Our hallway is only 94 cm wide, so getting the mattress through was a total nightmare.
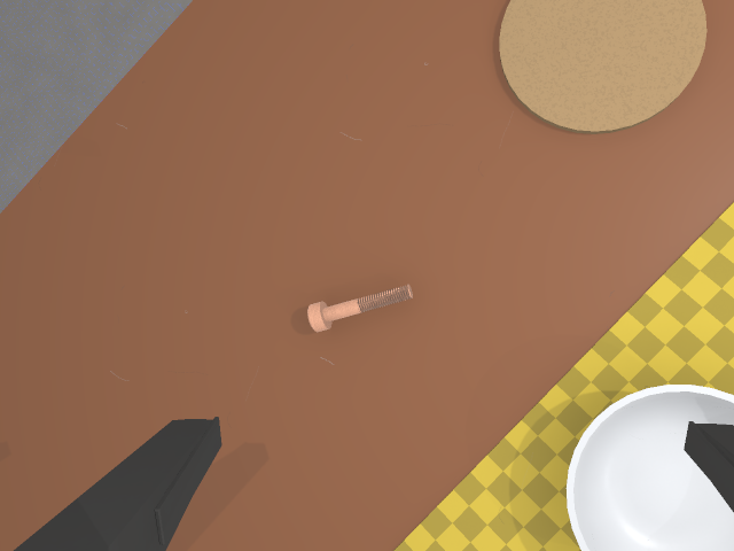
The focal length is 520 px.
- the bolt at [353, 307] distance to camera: 26.8 cm
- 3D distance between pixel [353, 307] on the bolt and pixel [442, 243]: 5.7 cm
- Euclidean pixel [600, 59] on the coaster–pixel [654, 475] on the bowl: 20.4 cm
